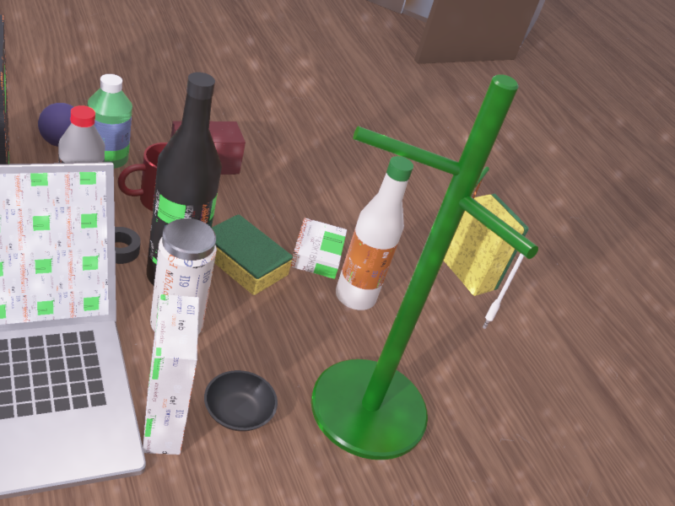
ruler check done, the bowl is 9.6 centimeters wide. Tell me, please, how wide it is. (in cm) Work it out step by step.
Actual span ~ 9.6 cm (as stated)
No estimate is needed, so the answer is 9.6 cm.
